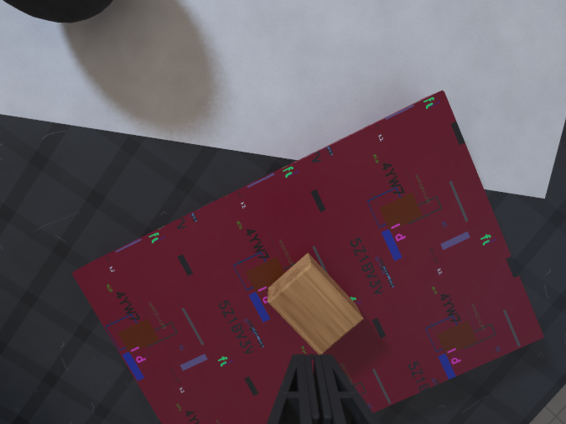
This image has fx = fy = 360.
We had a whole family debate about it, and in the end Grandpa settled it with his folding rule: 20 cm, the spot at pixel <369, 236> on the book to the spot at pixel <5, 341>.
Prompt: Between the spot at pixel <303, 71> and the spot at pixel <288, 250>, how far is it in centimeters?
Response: ~9 cm

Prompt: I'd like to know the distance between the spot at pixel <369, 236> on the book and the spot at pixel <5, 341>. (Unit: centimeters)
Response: 20 cm

